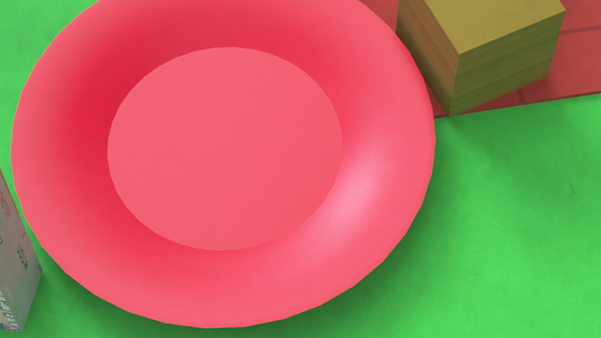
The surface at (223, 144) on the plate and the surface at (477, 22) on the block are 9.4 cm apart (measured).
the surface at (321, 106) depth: 46.5 cm
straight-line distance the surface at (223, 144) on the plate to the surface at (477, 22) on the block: 9.4 cm
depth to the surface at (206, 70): 47.3 cm
